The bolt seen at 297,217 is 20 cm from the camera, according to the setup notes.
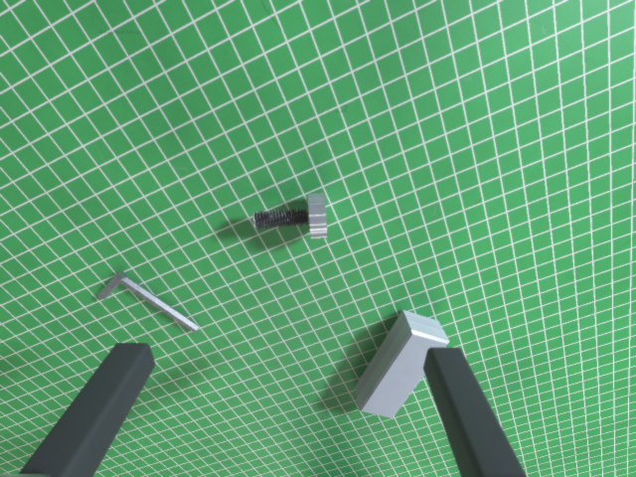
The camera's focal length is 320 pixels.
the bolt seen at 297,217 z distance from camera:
20 cm
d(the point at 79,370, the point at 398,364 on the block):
27.5 cm
